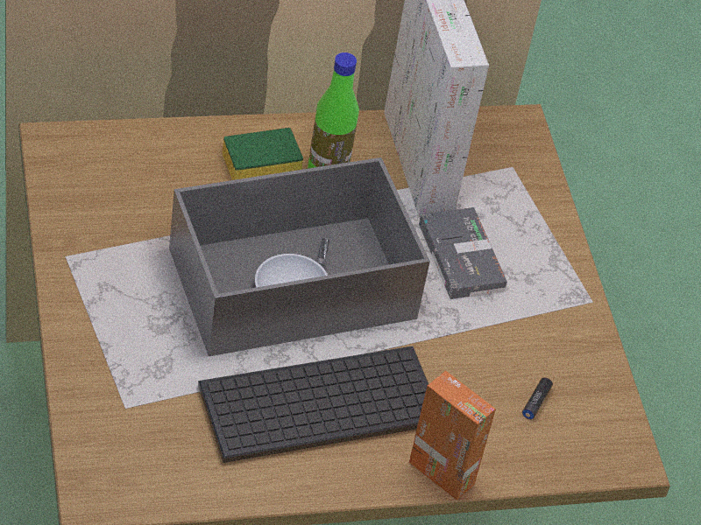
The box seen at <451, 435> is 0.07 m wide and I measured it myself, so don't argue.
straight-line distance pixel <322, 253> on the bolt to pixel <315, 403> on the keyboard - 0.21 m
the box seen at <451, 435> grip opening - 0.07 m
